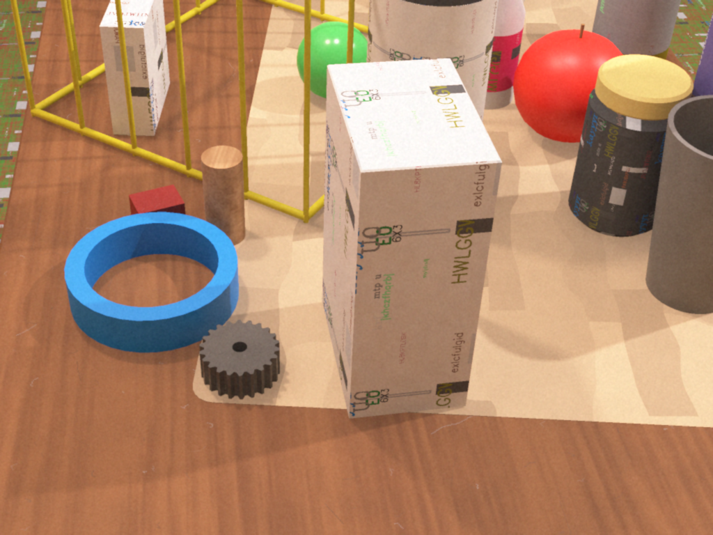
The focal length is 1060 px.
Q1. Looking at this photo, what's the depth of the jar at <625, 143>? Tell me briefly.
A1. It's about 24.9 inches away.

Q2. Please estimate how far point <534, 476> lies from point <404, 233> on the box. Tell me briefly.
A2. About 5.7 inches.

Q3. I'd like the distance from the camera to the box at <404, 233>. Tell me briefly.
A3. It's about 18.9 inches away.

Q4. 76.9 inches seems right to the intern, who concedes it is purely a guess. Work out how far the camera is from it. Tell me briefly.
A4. 18.9 inches.

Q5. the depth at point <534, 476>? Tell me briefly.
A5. It's roughly 20.8 inches from the lens.

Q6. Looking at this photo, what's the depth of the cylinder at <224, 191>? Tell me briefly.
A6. It's roughly 24.9 inches from the lens.

